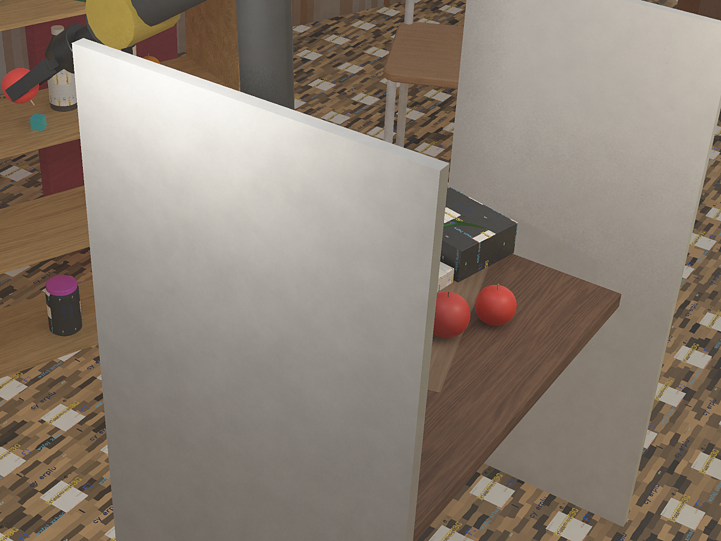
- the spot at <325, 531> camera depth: 167 centimetres
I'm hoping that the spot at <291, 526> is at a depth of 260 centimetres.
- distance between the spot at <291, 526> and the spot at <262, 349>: 29 centimetres
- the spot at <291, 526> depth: 170 centimetres
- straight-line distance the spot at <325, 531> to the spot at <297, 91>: 309 centimetres
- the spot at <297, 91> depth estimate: 458 centimetres
